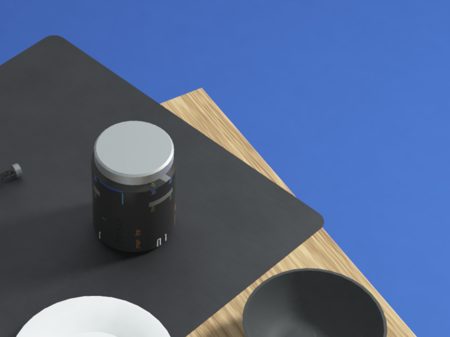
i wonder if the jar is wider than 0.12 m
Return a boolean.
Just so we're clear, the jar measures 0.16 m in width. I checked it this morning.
True
